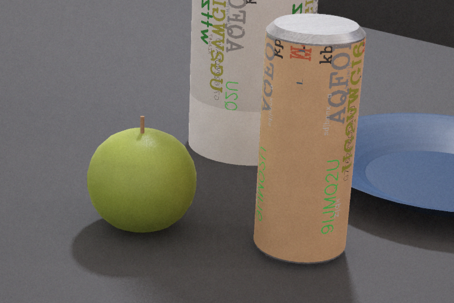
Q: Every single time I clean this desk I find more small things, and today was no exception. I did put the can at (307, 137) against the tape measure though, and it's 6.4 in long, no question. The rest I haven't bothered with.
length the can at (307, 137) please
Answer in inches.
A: 6.4
